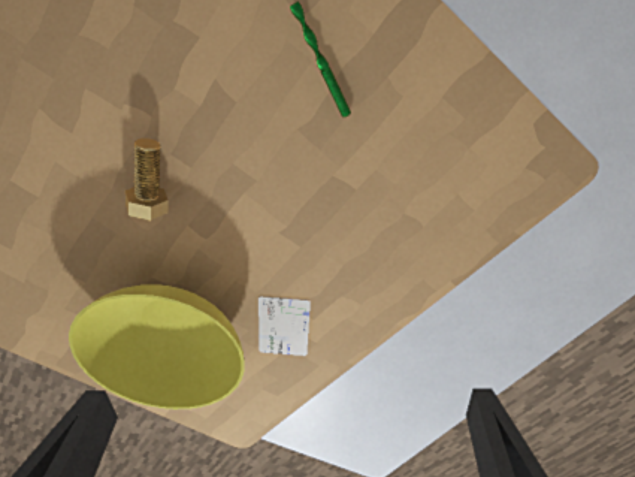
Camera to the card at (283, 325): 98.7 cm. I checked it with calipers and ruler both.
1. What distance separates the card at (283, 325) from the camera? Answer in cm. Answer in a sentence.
It's 98.7 cm away.
